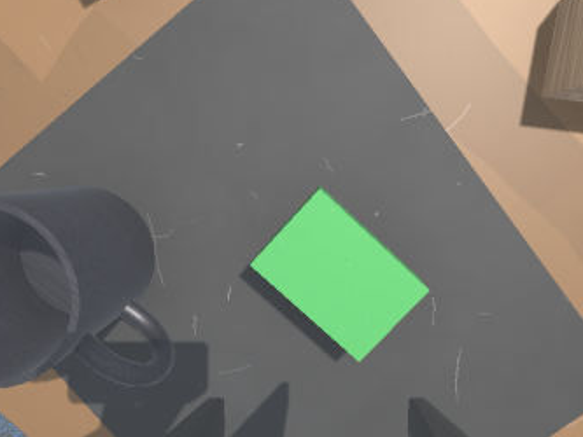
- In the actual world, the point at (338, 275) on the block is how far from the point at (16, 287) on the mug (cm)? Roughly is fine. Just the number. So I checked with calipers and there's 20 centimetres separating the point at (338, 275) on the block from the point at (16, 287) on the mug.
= 20
